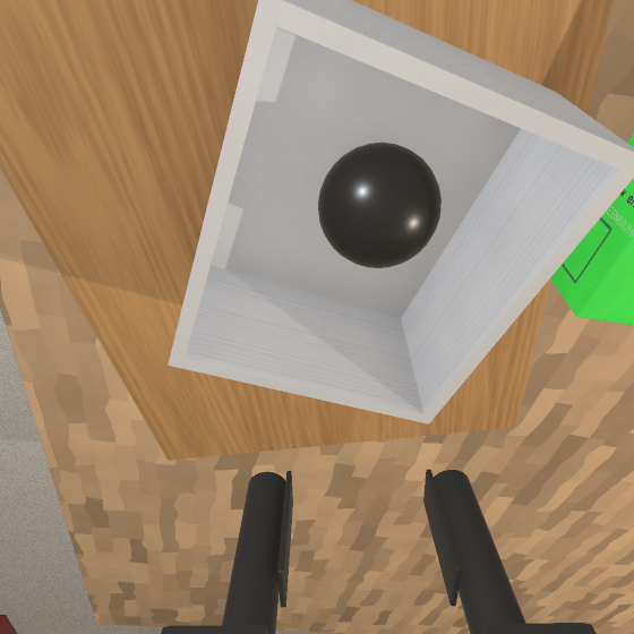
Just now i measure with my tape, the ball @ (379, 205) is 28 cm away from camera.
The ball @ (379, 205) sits 28 cm from the camera.
